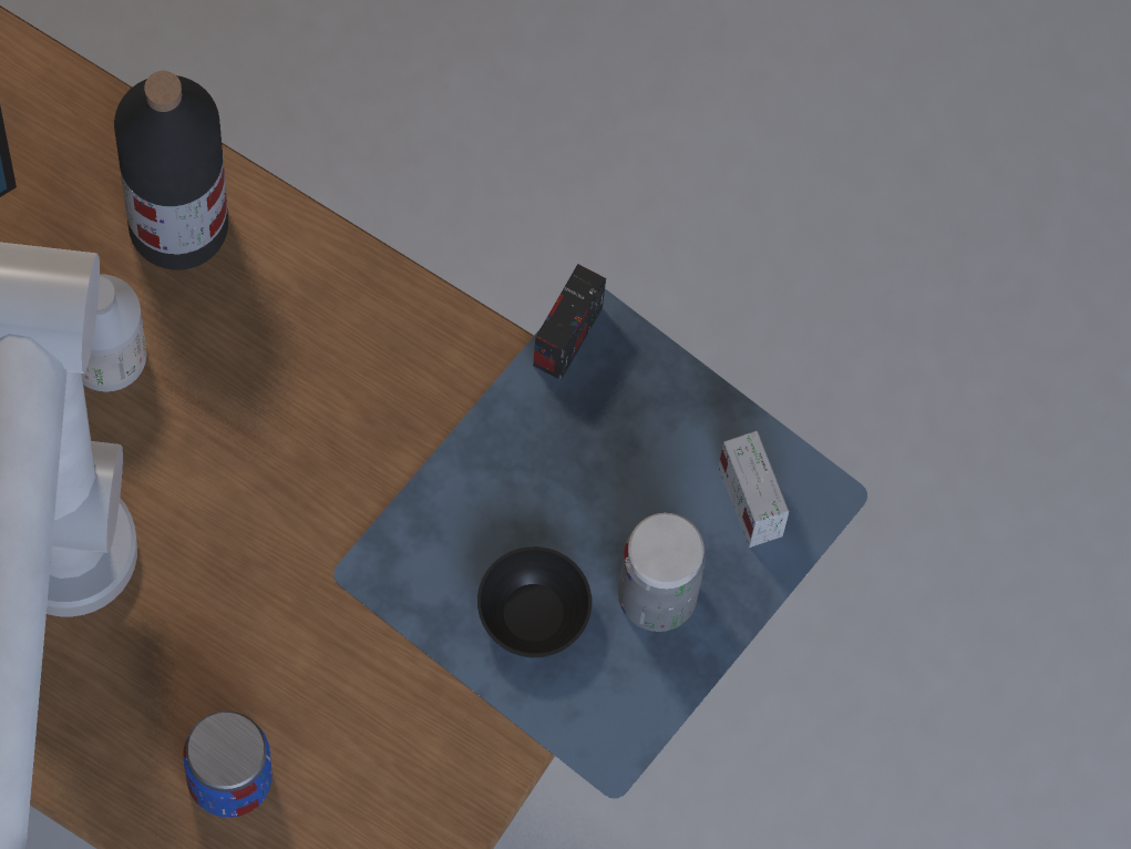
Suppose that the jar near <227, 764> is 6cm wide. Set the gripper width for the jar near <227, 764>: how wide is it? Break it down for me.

True span ≈ 6.0 cm (from the question)
Answer: 6.0 cm
